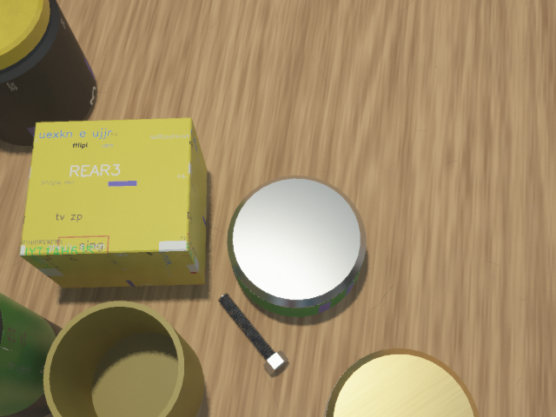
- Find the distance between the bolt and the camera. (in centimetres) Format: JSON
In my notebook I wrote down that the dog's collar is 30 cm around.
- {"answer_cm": 39.8}
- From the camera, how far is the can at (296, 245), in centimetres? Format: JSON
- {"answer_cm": 39.1}
